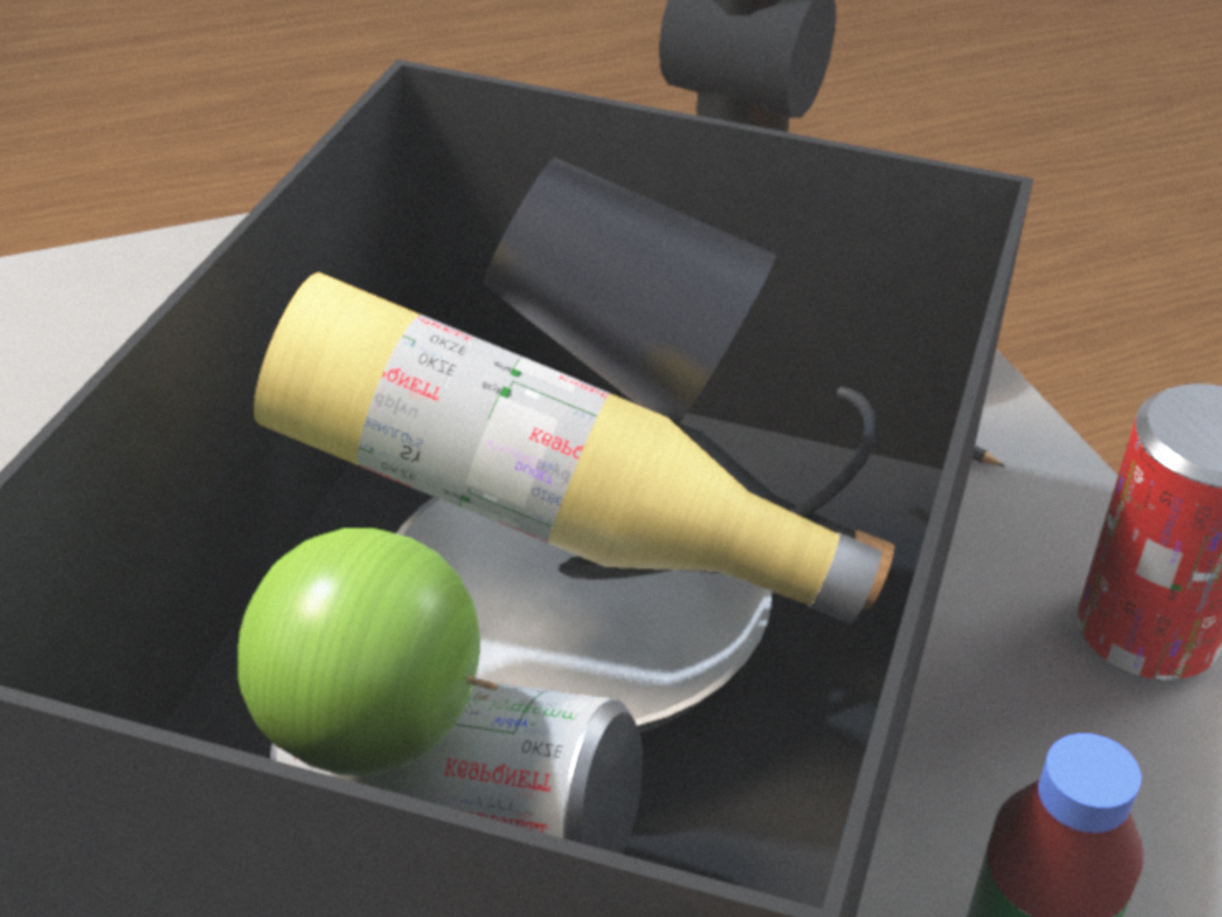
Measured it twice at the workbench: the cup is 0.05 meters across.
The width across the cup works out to 0.05 meters.
